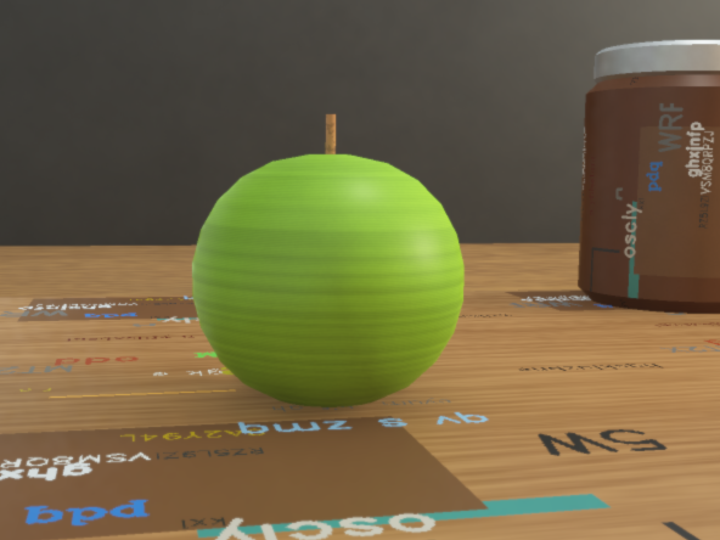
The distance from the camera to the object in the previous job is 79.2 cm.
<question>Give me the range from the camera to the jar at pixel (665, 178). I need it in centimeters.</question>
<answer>Around 41 cm.</answer>
